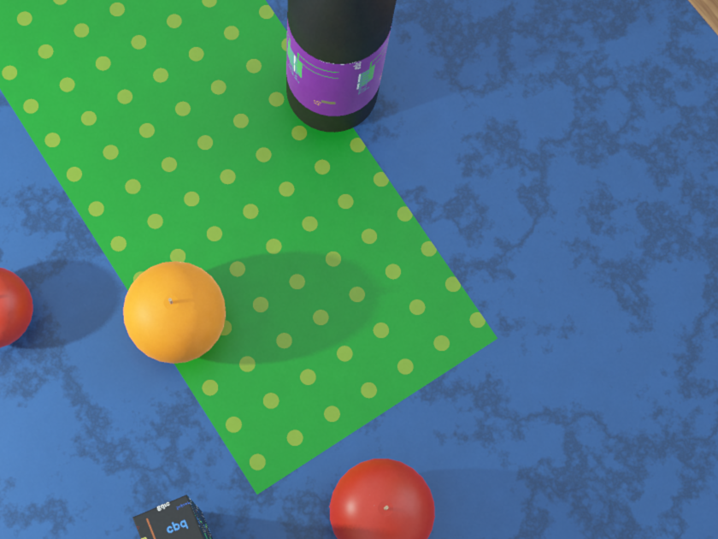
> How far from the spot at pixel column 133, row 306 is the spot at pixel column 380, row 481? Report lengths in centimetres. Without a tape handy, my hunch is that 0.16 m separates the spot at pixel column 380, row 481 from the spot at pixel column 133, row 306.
Close to 22.5 centimetres.
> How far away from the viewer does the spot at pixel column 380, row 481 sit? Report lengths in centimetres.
Estimated at 101.1 centimetres.
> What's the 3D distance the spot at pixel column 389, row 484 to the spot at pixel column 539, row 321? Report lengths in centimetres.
19.8 centimetres
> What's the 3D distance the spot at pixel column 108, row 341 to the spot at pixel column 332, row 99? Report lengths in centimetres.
Estimated: 25.9 centimetres.
